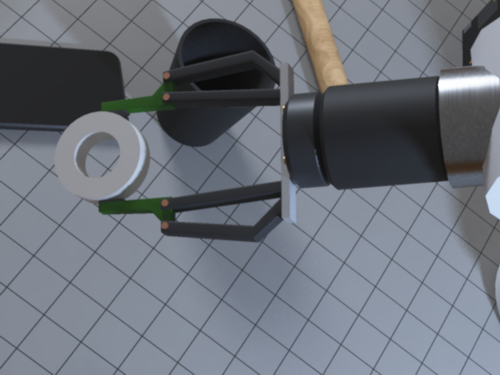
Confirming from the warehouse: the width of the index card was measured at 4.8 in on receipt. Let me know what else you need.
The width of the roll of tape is 2.5 in.
